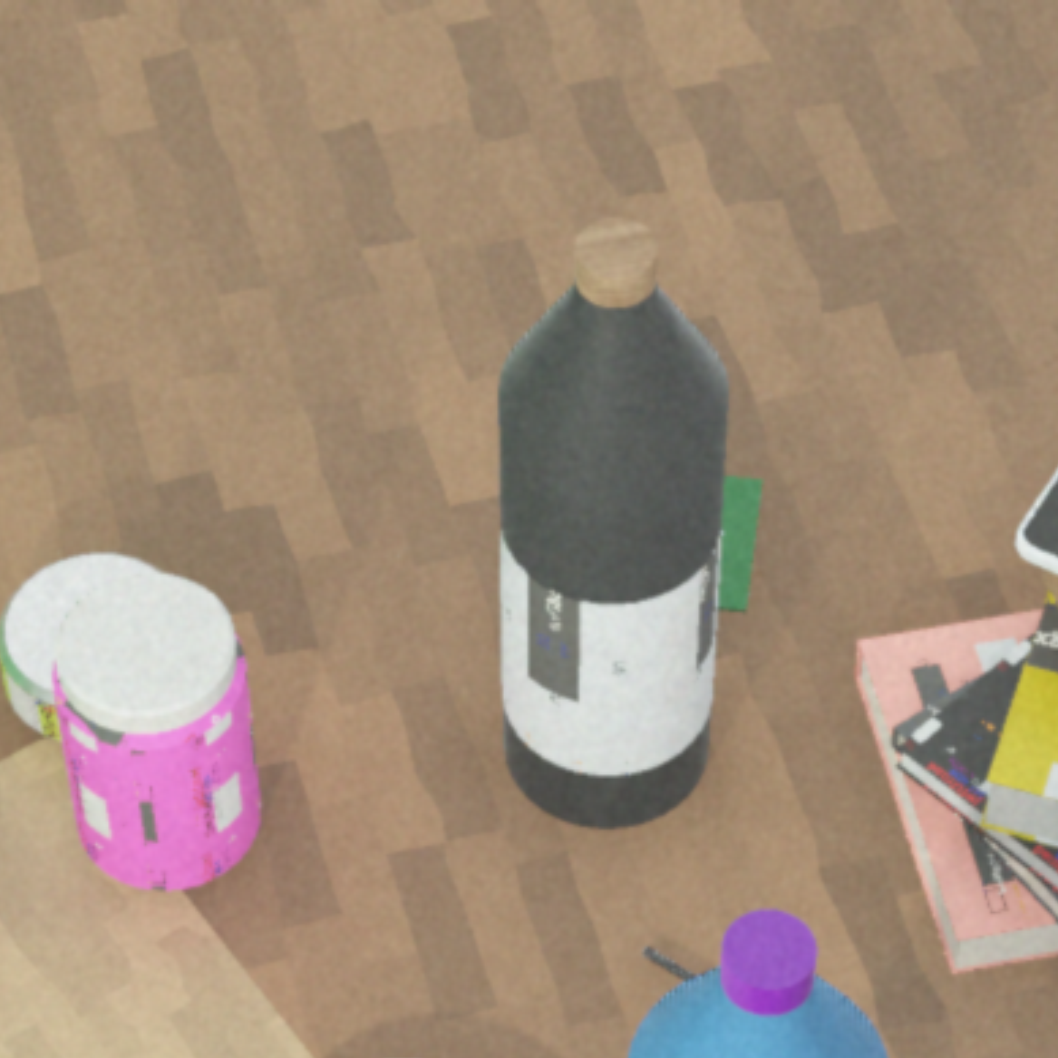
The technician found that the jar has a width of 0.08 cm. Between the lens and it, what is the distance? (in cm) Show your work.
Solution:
0.08 cm can't be right, so I'll go by the picture.
Real size: about 7.5 cm
Opposite edges: (64, 742), (250, 721)
Size in pixels = sqrt((250 - 64)^2 + (742 - 721)^2) = 187 px
Focal length: about 3810 px
Distance = focal length * real size / size in pixels = 3810 * 7.5 / 187 = 152.8 cm
